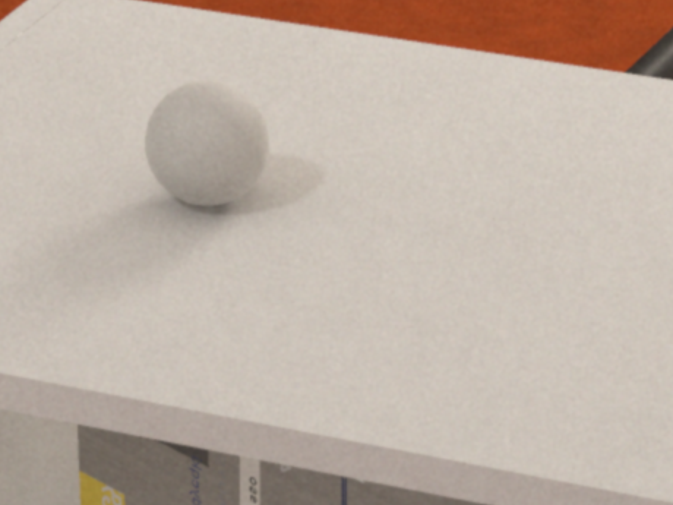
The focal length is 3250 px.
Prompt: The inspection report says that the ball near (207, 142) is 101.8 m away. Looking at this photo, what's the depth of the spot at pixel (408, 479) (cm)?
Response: roughly 90.3cm

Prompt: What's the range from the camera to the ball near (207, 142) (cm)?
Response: Roughly 101.8cm. The 101.8 m figure must have the wrong number or unit.

